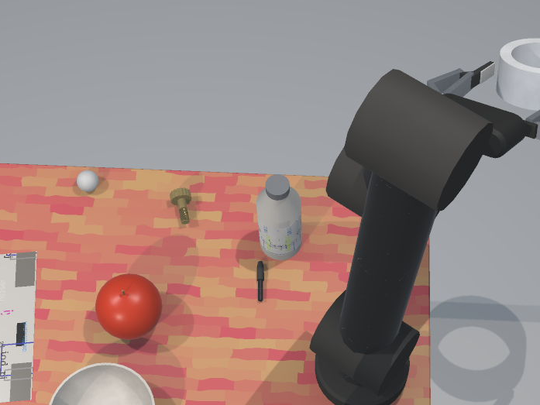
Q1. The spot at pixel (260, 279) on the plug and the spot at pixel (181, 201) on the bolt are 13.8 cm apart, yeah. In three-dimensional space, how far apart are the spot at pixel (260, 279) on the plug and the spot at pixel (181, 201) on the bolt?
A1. 13.8 cm

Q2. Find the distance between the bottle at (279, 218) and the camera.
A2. 111.4 cm

